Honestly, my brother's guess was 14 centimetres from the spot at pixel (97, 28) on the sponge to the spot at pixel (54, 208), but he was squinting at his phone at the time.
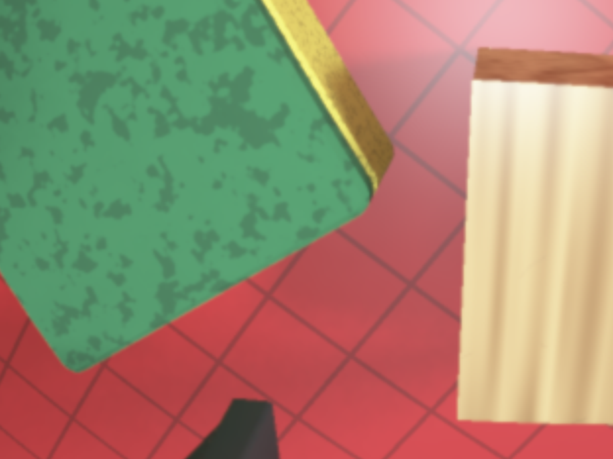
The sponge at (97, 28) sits 9.9 centimetres from the camera.
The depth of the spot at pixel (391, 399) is 14.1 centimetres.
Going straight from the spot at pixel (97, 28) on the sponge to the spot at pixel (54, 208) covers 2.8 centimetres.
